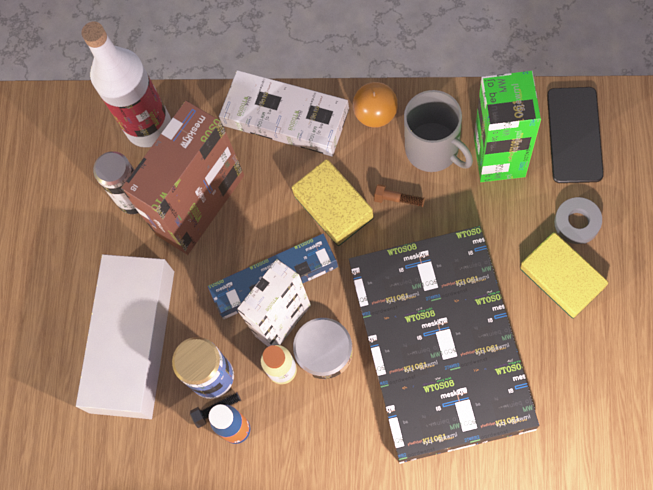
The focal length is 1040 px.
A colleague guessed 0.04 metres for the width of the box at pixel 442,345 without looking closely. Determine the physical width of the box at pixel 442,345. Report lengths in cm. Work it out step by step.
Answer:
Distance ≈ 146.4 cm
Edge pixels: (374, 361), (510, 327)
Size in pixels = √((510 − 374)² + (361 − 327)²) = 140 px
Physical size = distance × size in pixels ÷ focal length = 146.4 × 140 ÷ 1040 = 19.7 cm
